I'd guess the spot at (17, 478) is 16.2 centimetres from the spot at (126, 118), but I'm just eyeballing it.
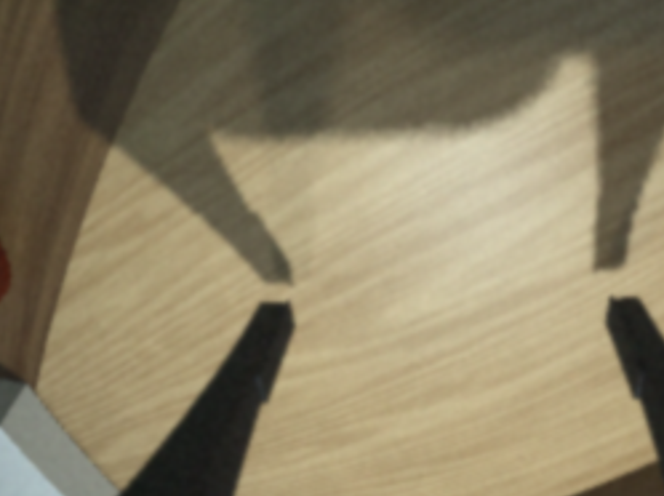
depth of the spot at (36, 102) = 11 centimetres
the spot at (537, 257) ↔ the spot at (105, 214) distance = 10.2 centimetres
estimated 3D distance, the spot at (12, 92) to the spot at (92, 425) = 12.8 centimetres
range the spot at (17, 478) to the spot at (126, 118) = 17.1 centimetres
